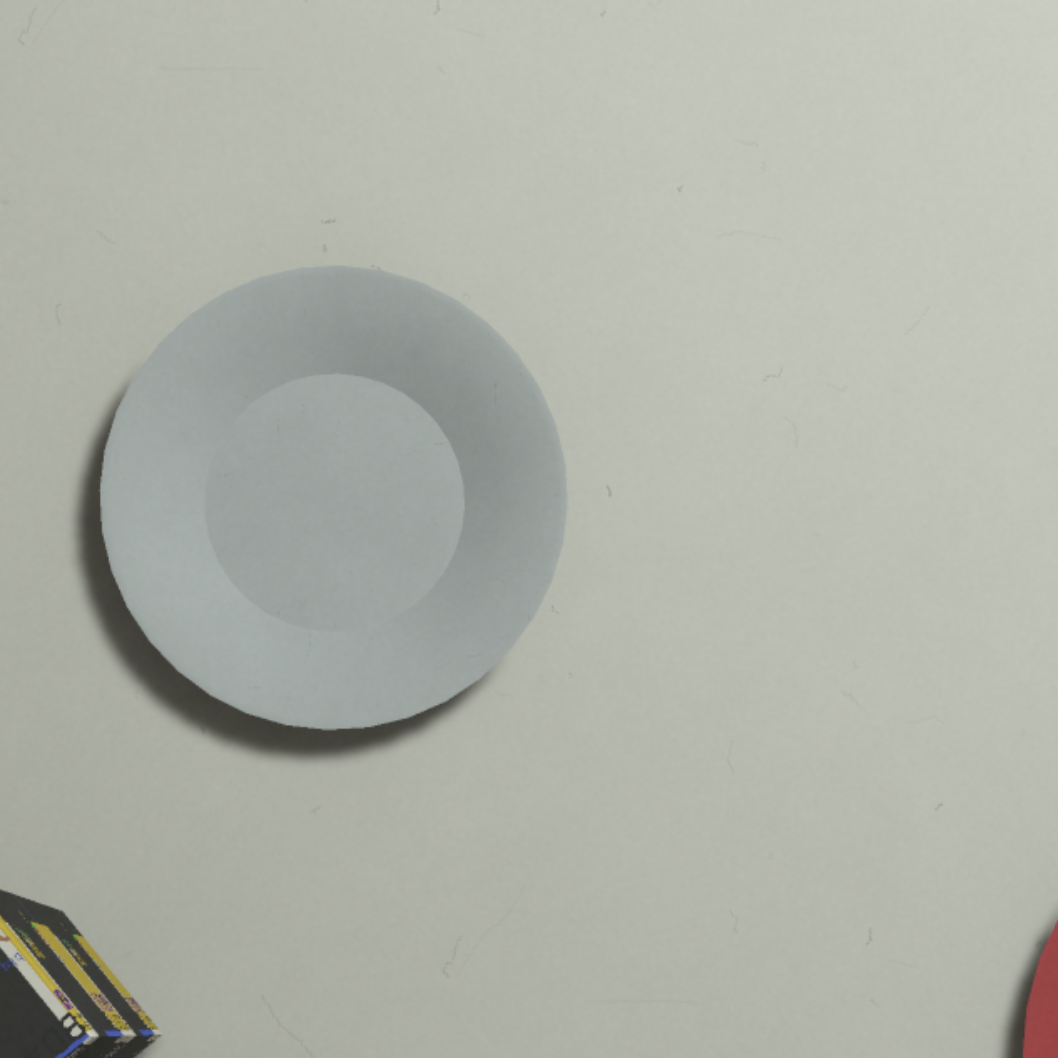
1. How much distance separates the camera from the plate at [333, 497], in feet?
4.2 ft
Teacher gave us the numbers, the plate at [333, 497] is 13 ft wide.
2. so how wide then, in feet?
That 13 ft doesn't fit this picture. I'd estimate 0.5 ft.
